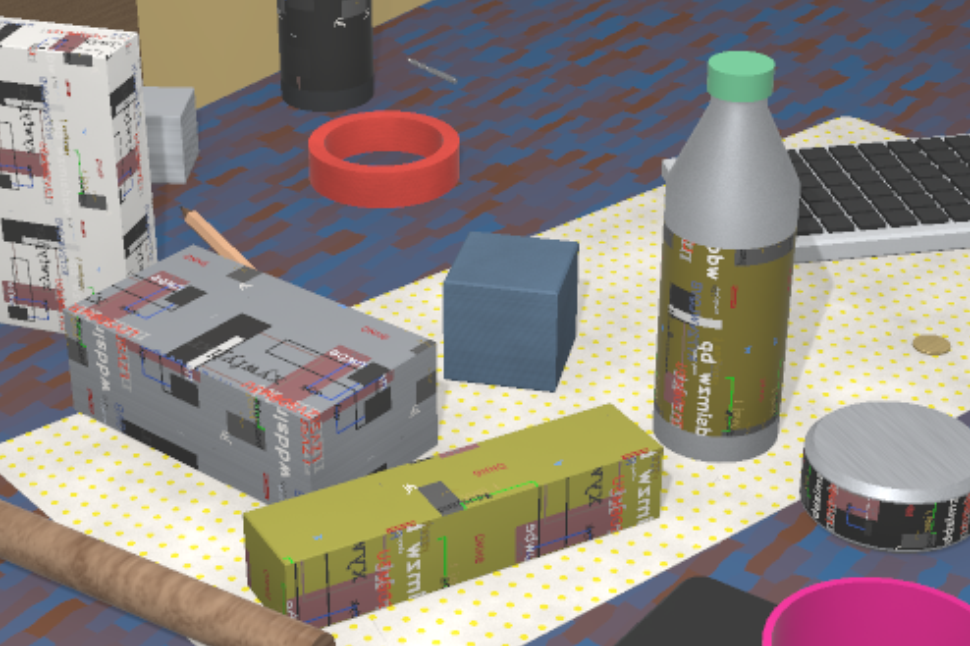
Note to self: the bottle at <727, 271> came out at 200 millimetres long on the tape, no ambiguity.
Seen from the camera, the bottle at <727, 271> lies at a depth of 932 millimetres.
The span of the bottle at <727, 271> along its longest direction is 200 millimetres.
